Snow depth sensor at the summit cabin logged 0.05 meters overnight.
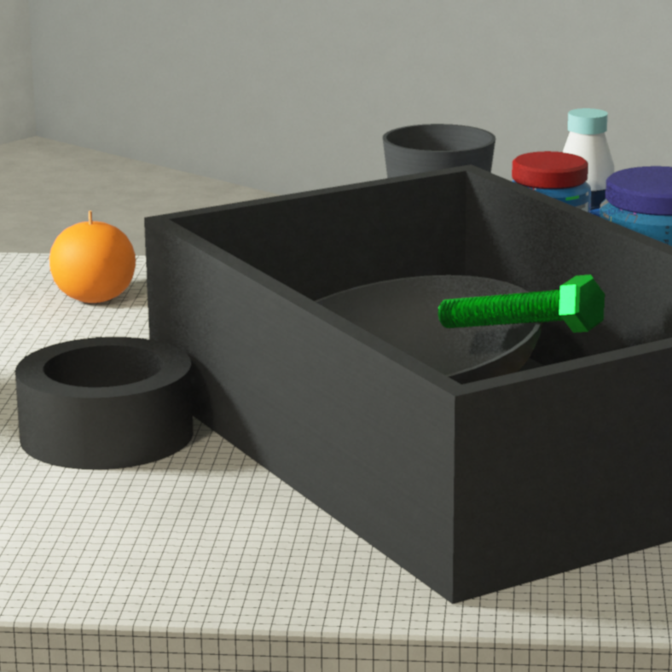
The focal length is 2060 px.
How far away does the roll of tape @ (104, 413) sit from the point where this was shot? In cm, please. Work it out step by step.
Physical span ~ 10.8 cm
Edge pixels: (17, 407), (191, 398)
Span in pixels = sqrt((191 - 17)**2 + (407 - 398)**2) = 174 px
Distance from the camera = focal length * physical span / span in pixels = 2060 * 10.8 / 174 = 127.9 cm
